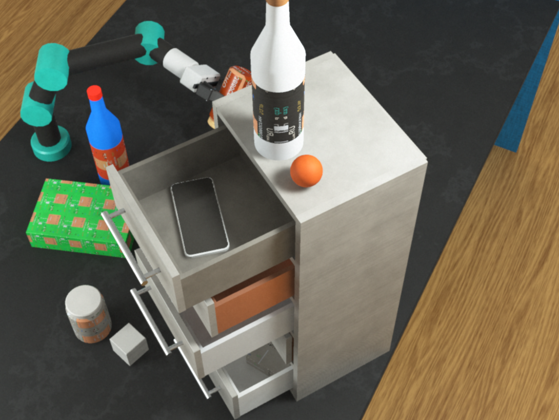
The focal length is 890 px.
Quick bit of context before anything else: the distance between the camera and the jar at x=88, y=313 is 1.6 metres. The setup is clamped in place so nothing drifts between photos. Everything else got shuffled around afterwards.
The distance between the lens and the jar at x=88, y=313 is 1.6 metres.
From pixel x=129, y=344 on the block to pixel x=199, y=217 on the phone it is 0.4 metres.
